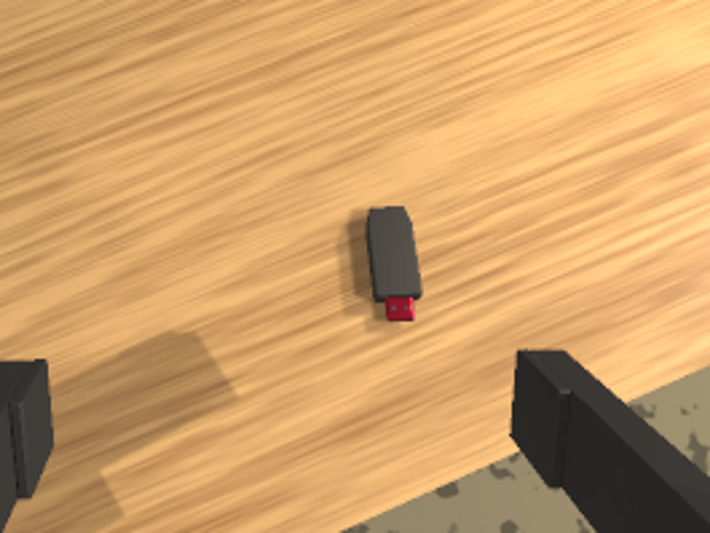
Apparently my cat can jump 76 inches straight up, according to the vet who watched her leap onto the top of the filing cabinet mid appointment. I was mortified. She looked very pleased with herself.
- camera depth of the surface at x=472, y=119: 10.2 inches.
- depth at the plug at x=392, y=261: 8.9 inches.
